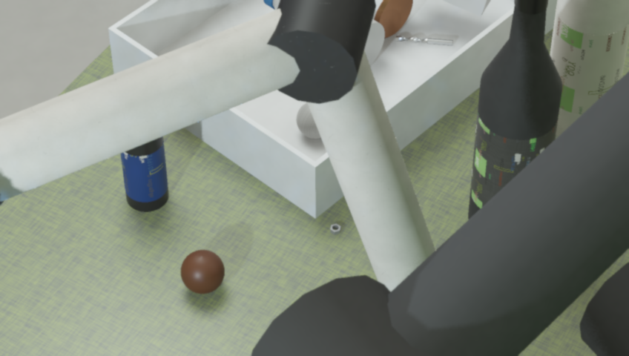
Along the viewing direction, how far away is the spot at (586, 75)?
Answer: roughly 169.9cm
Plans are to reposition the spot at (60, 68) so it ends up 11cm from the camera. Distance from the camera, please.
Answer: roughly 309.7cm
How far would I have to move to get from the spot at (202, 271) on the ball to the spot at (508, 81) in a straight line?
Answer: roughly 34.1cm
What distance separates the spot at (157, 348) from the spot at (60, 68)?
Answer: roughly 158.9cm
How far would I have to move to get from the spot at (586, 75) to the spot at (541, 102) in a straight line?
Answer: roughly 18.3cm
